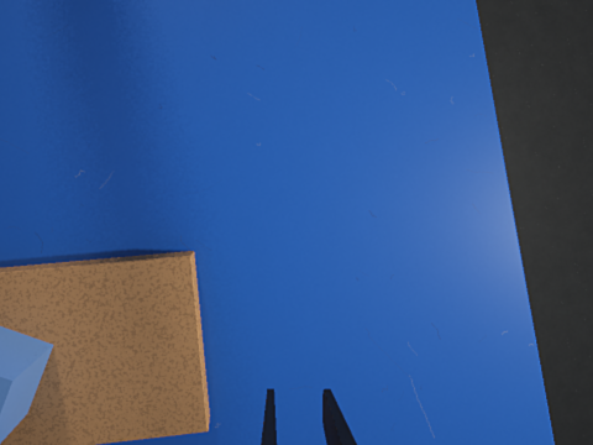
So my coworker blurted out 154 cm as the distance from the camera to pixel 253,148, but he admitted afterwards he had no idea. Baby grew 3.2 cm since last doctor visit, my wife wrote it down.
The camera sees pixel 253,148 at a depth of 29 cm.
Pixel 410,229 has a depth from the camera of 31 cm.
